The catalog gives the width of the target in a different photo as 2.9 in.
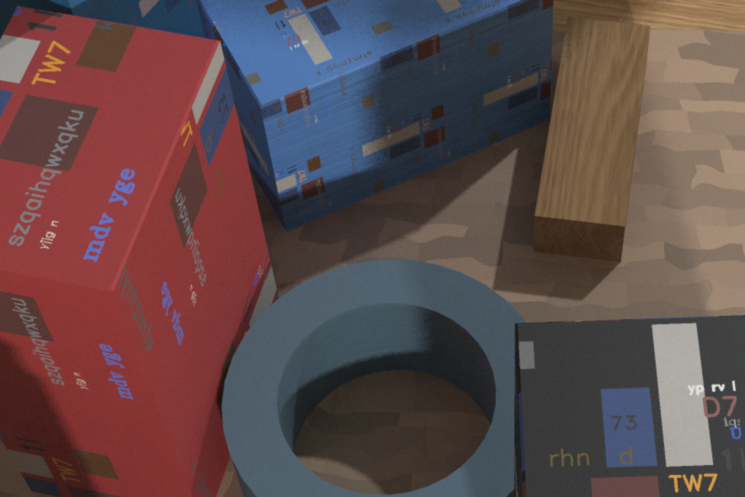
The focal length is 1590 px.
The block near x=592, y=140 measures 1.4 in across.
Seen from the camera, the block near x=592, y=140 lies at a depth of 25.2 in.
